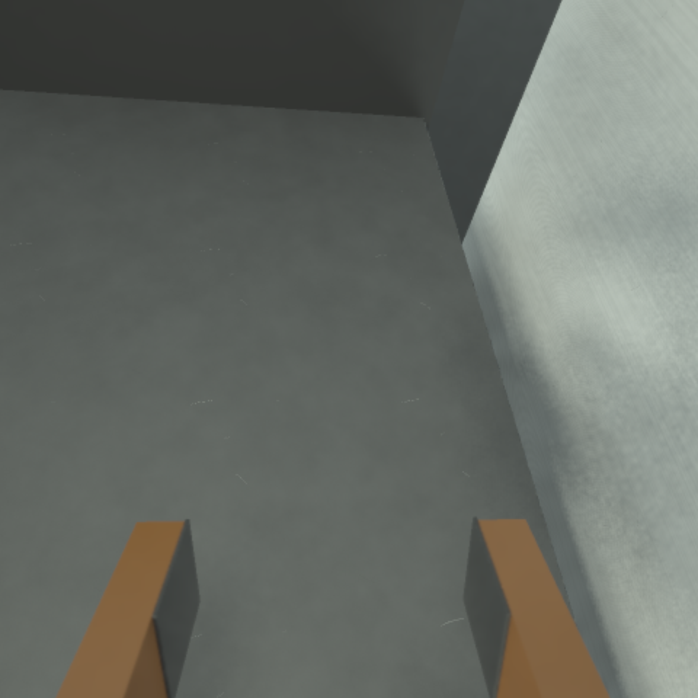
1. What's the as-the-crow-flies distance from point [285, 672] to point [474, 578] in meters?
0.35 meters
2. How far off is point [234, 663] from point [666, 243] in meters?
0.52 meters
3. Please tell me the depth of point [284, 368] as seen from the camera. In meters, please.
0.534 meters
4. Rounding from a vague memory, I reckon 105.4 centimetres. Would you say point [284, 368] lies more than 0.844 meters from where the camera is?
no
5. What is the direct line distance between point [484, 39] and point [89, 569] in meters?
2.679 meters
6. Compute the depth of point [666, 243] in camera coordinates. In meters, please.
0.55 meters
